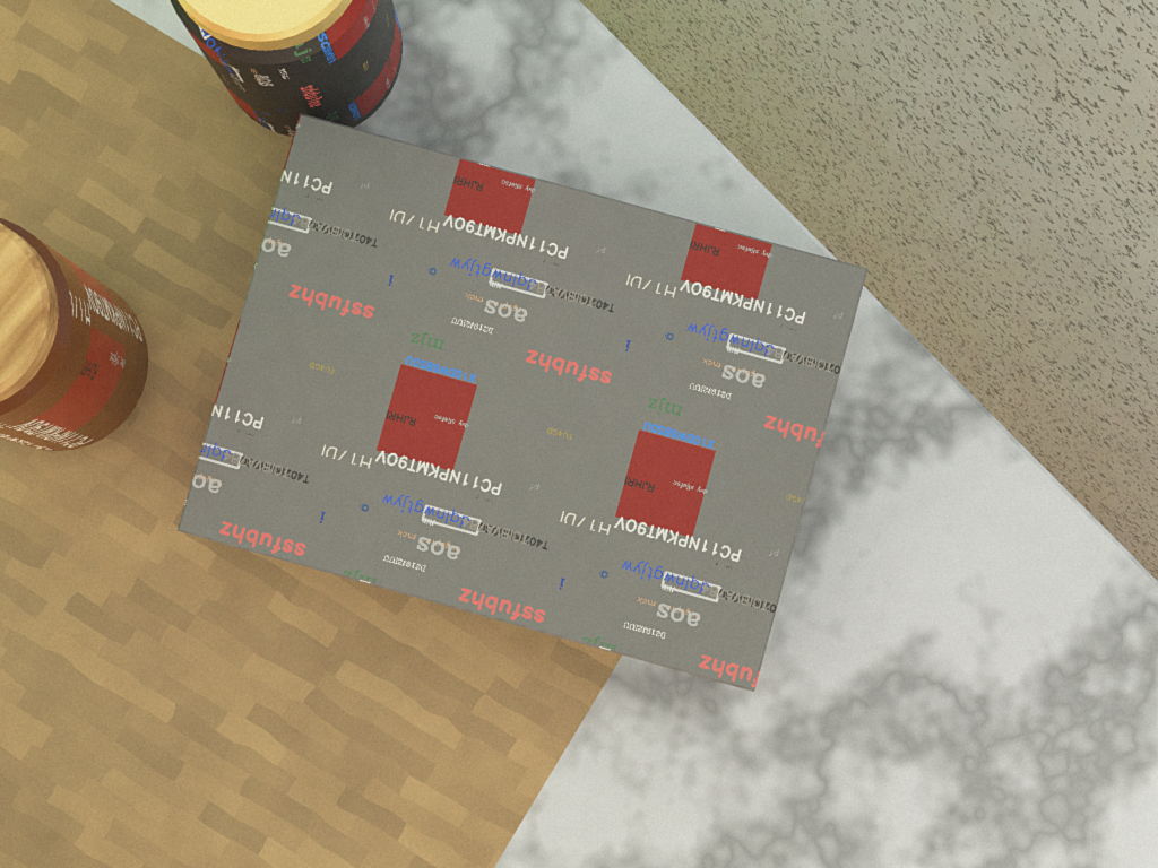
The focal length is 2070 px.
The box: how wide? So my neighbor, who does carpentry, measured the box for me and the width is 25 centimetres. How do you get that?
Real span = 25.0 cm (from the question)
Answer: 25.0 cm
